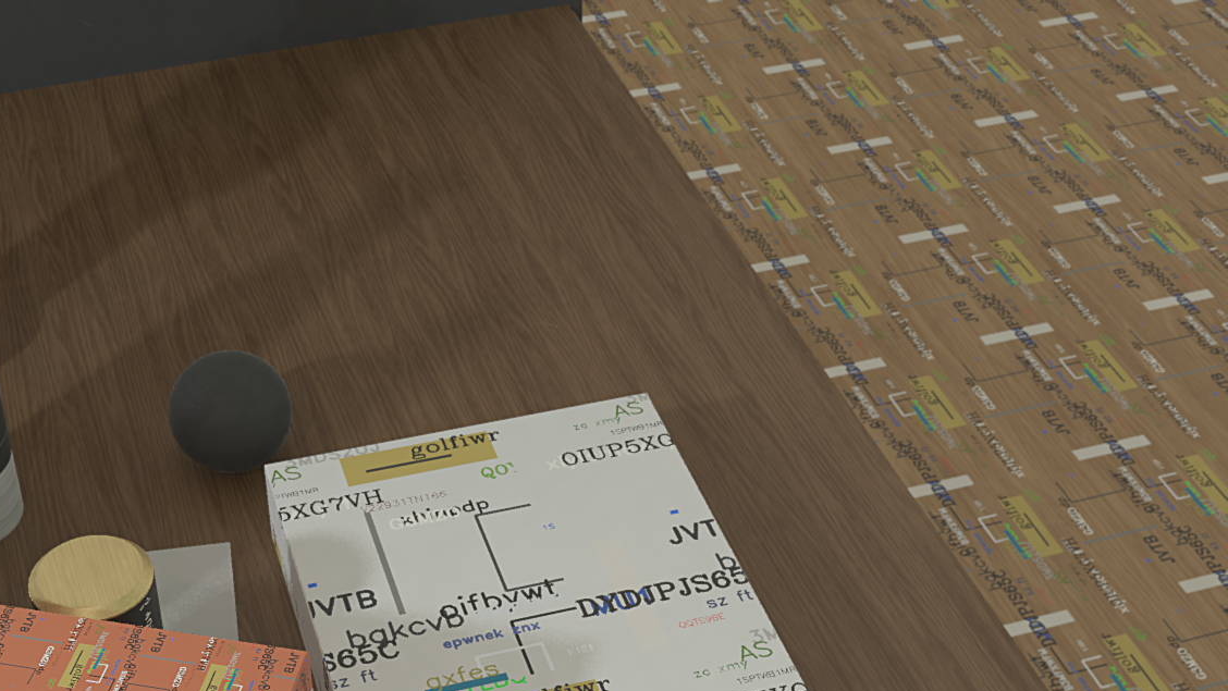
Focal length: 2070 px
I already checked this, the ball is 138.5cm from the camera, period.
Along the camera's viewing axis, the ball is 138.5cm out.
